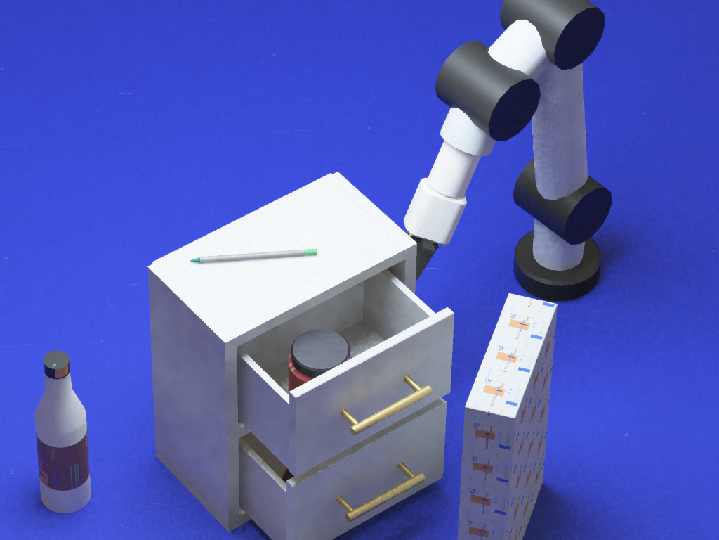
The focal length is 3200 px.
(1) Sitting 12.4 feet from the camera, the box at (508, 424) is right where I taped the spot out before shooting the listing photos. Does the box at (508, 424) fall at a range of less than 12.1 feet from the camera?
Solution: nope
